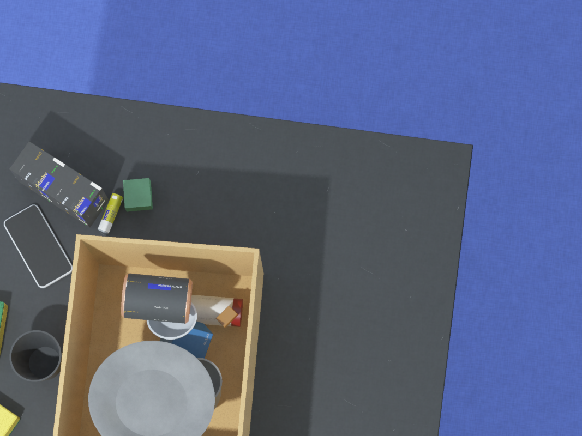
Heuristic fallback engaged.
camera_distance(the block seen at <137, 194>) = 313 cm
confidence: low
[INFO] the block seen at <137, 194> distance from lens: 271 cm.
